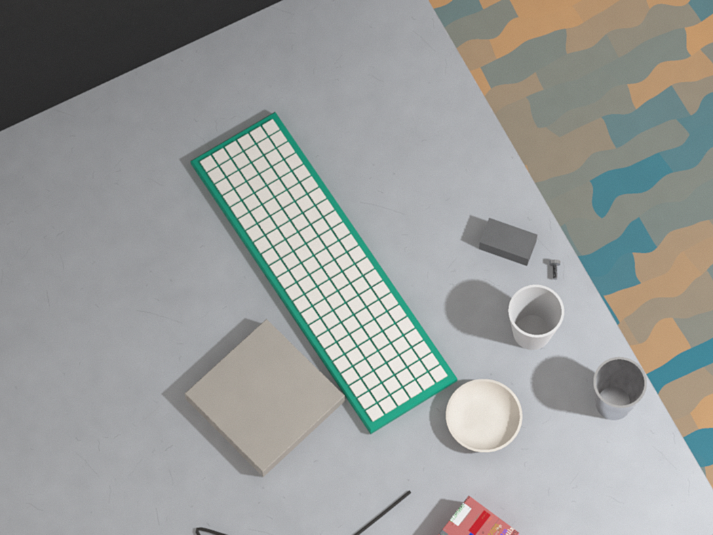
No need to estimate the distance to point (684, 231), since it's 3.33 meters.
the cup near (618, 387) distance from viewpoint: 2.64 meters.
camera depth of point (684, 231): 3.33 meters.
